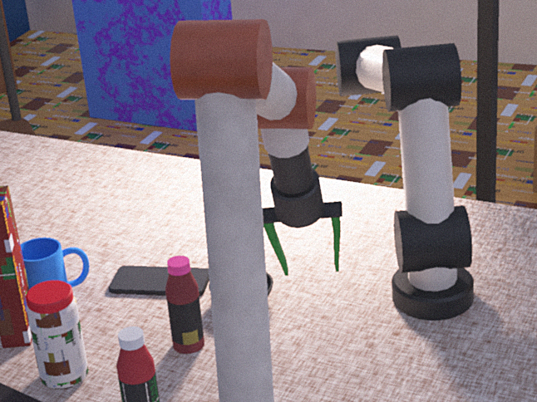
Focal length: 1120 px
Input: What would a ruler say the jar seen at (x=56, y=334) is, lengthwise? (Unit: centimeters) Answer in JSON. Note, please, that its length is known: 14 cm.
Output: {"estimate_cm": 14}
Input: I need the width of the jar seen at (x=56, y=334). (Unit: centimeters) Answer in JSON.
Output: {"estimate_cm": 6}
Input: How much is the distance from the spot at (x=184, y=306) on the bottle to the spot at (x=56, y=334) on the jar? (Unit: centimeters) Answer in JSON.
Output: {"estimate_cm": 17}
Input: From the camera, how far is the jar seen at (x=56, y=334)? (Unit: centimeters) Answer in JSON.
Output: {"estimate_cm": 140}
